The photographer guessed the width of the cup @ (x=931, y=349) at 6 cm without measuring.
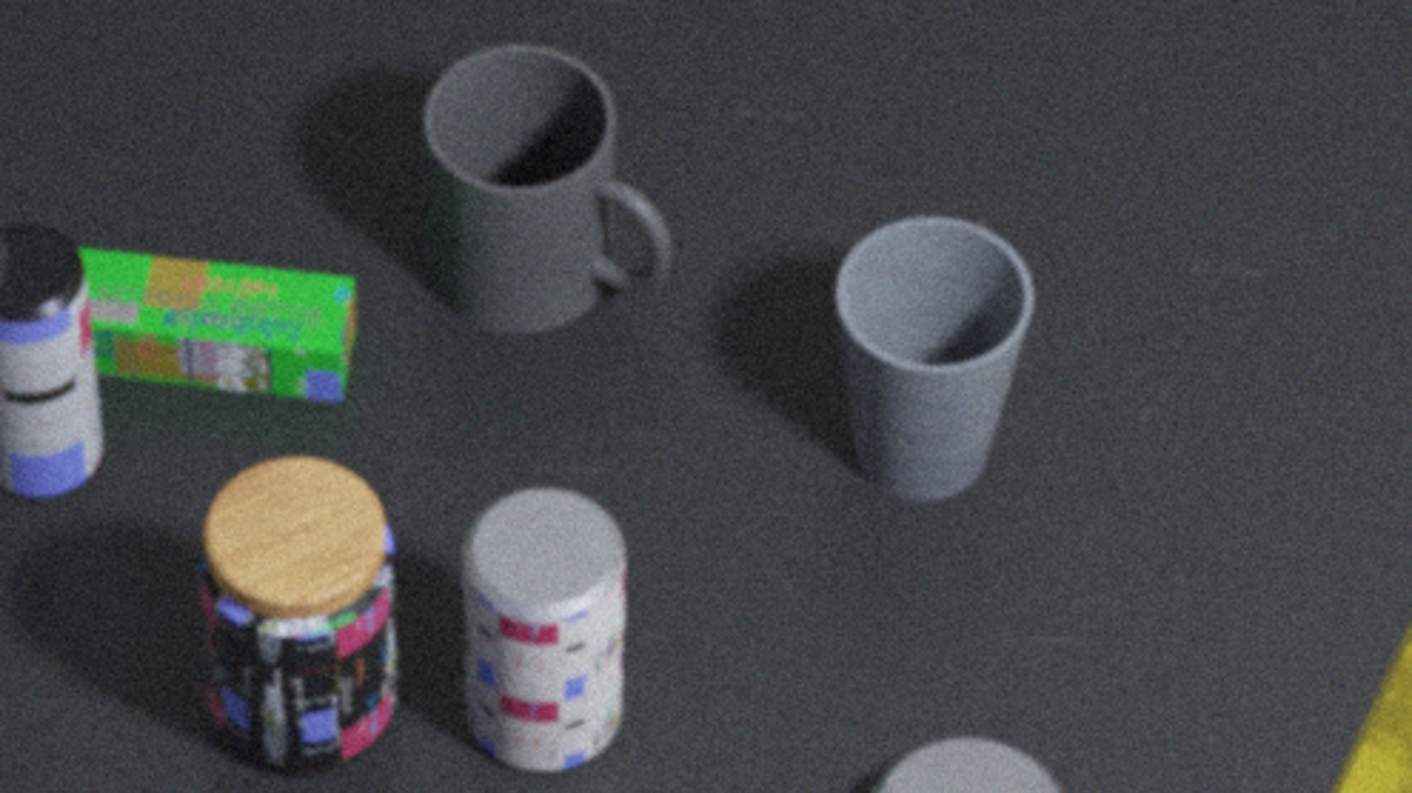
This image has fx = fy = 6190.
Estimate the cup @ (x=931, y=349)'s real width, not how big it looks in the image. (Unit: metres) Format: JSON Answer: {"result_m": 0.07}
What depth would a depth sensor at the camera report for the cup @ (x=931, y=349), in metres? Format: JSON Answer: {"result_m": 2.7}
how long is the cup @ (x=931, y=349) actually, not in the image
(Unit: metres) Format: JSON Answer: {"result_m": 0.12}
